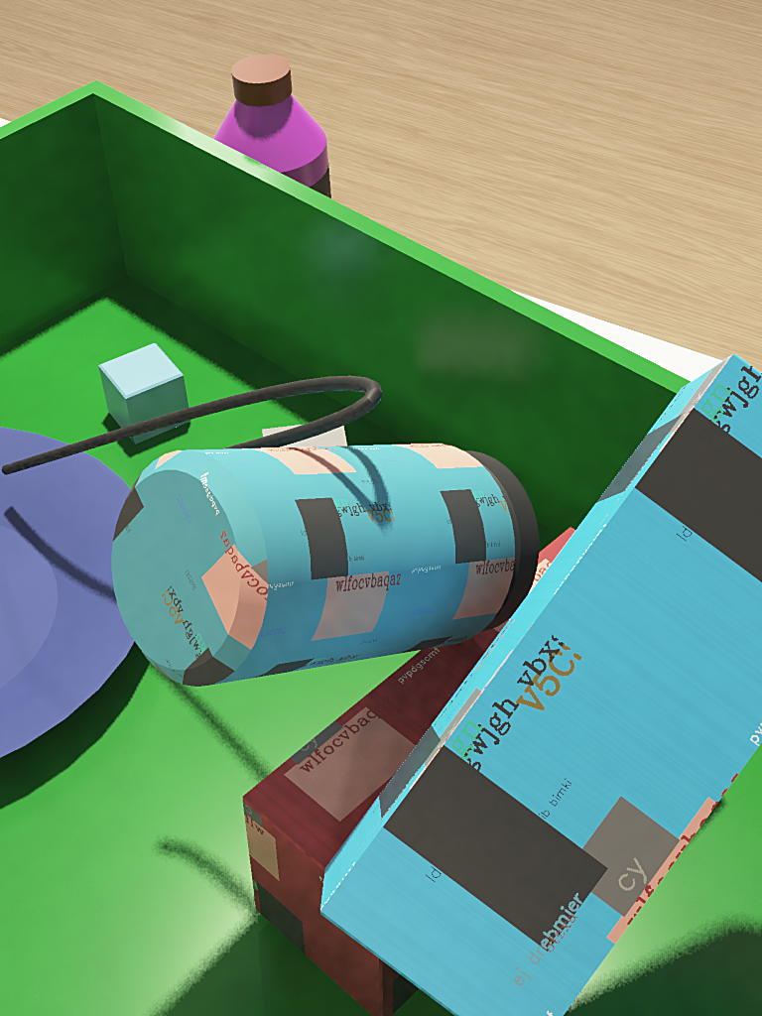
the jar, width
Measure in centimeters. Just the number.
7.3
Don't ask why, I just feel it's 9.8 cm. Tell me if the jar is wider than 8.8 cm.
No
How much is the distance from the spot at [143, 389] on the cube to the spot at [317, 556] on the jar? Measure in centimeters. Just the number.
32.7
